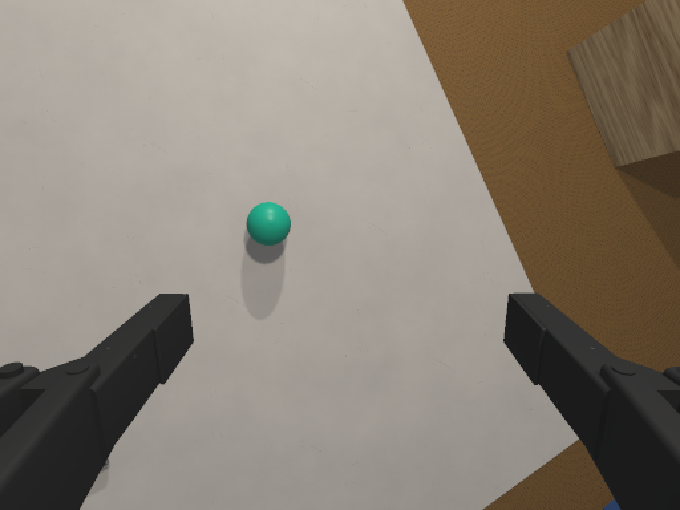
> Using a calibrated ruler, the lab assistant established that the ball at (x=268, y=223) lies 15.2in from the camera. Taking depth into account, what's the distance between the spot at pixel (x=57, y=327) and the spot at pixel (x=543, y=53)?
Around 60.7in.
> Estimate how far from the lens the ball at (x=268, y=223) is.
15.2in.
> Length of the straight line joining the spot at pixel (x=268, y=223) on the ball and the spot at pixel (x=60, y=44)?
Around 9.4in.
